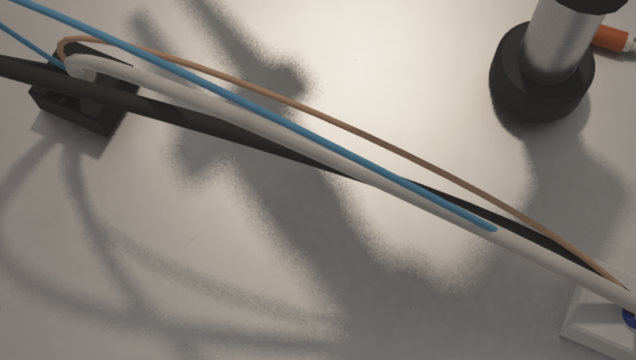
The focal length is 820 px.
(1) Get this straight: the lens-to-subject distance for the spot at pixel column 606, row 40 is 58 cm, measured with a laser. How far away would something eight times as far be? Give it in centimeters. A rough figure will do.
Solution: 464 cm
